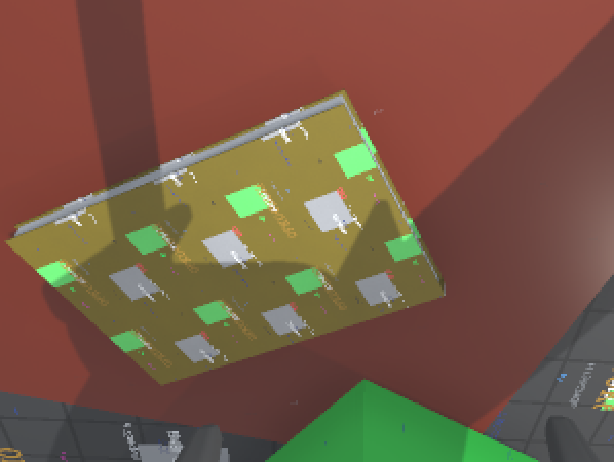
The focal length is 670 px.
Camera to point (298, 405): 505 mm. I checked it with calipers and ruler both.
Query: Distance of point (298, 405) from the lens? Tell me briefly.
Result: It's 505 mm.
